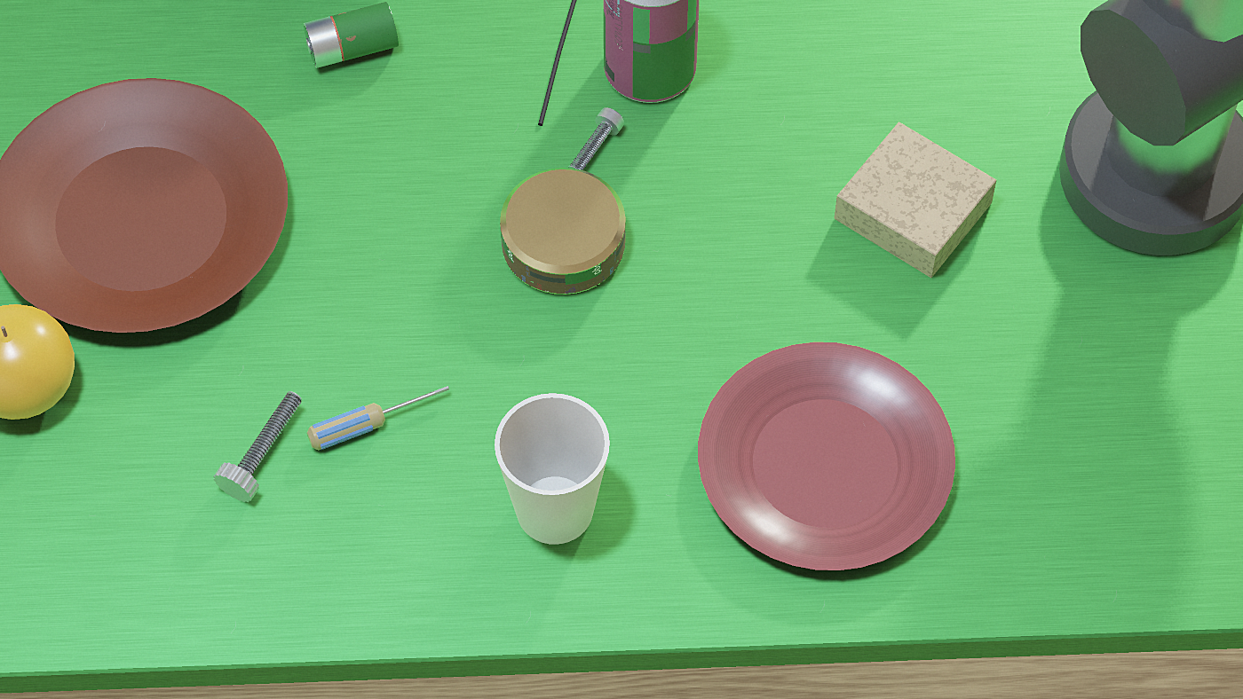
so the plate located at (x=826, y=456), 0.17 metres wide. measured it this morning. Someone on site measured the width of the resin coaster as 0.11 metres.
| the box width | 0.09 metres |
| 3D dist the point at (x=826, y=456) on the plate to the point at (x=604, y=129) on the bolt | 0.3 metres |
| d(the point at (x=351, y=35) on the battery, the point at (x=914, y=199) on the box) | 0.42 metres |
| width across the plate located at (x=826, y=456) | 0.17 metres |
